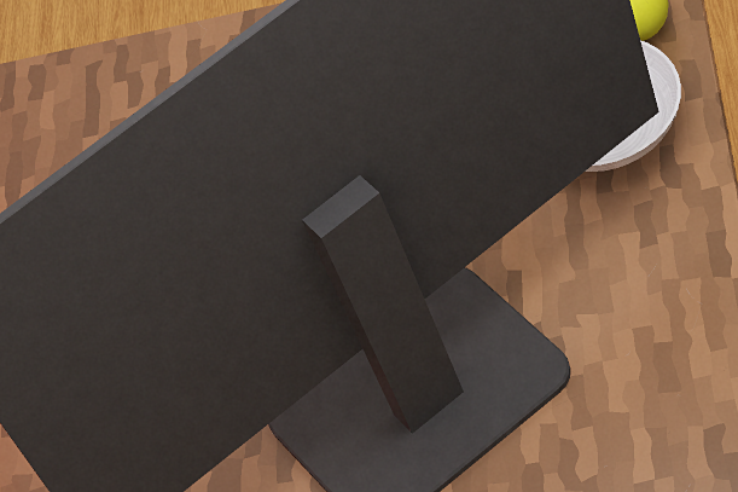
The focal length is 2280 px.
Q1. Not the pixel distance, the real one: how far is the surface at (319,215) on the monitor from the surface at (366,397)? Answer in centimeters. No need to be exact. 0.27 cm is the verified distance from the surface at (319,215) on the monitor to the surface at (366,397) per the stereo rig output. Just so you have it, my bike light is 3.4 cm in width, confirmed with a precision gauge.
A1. I think there's been a mix-up: it looks like 27 cm, not 0.27 cm.

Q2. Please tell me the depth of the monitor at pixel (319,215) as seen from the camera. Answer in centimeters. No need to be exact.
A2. 167 cm.

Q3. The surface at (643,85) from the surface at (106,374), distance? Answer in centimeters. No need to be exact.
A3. 50 cm.

